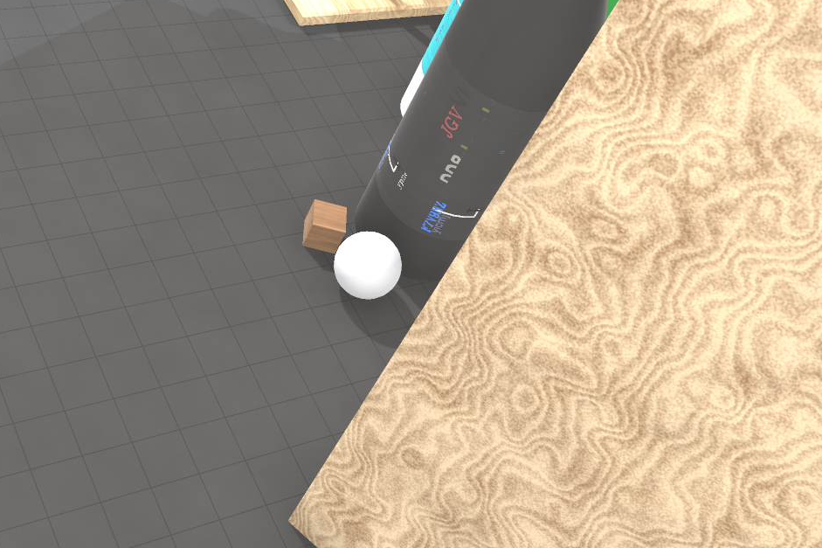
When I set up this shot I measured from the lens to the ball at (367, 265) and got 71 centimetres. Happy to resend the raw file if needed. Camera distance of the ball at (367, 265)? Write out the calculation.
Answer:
Distance = 71.0 cm, as given
So the depth is 71.0 cm.
